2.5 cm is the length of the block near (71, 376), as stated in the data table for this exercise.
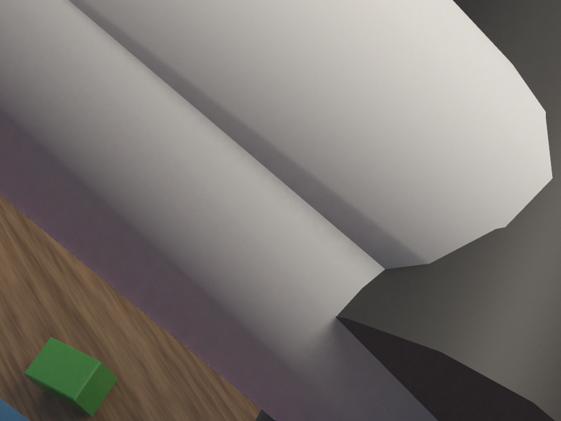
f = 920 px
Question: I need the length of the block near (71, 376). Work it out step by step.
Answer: Actual size ~ 2.5 cm (from the question)
No estimate is needed, so the answer is 2.5 cm.
